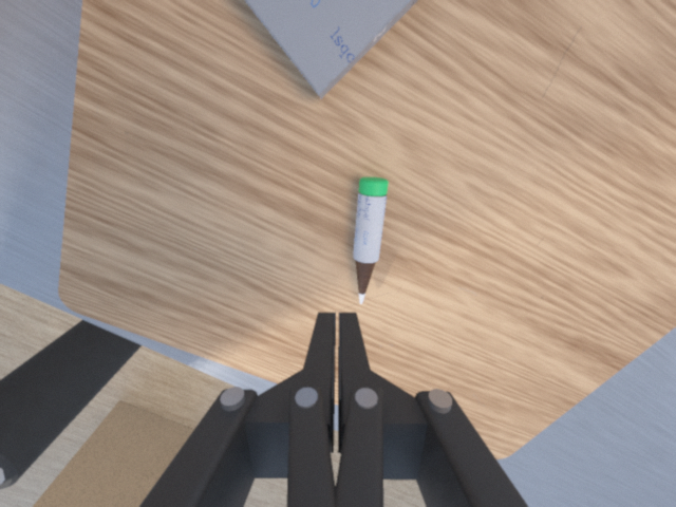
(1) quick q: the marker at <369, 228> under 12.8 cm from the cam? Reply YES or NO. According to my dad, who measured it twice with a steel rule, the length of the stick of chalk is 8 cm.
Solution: NO
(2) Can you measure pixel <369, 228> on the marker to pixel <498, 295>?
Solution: 11.6 cm
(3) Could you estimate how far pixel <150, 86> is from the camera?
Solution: 14.8 cm
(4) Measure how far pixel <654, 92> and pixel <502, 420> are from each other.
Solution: 27 cm
